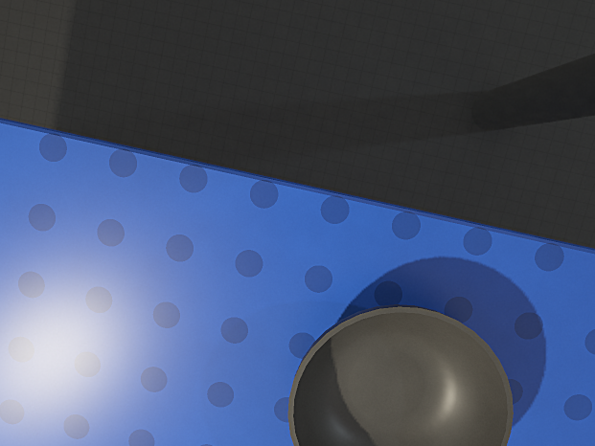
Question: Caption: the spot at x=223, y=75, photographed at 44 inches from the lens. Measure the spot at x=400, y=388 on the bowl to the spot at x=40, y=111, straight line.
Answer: 43.6 inches

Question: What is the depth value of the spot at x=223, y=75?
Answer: 44 inches

